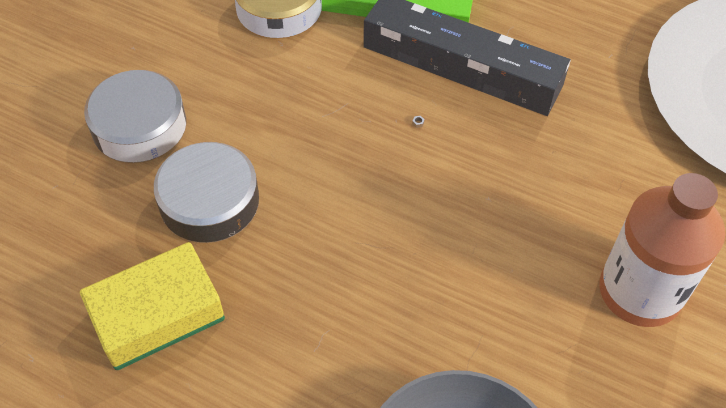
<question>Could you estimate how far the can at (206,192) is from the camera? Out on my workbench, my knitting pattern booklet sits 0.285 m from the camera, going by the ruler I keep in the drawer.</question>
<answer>~0.742 m.</answer>
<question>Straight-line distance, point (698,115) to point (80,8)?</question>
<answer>~0.606 m.</answer>
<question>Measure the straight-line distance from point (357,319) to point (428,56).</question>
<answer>~0.271 m.</answer>
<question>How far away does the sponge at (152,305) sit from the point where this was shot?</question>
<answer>~0.683 m.</answer>
